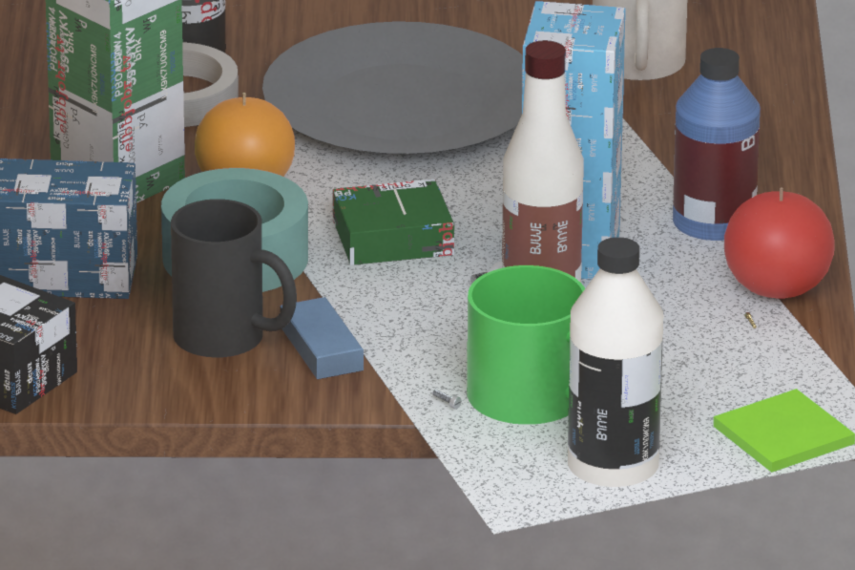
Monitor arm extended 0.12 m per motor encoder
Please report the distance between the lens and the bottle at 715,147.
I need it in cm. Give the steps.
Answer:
Physical span: about 6.4 cm
Edge pixels: (674, 142), (757, 145)
Span in the image = sqrt((757 - 674)^2 + (145 - 142)^2) = 83 px
Focal length: about 5570 px
Depth = focal length * physical span / span in the image = 5570 * 6.4 / 83 = 429.5 cm
